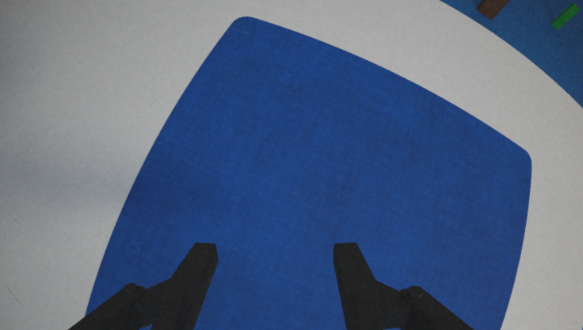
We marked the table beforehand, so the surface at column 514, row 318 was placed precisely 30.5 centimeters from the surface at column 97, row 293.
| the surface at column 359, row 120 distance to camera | 18.4 centimeters |
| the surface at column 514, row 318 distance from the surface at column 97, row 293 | 30.5 centimeters |
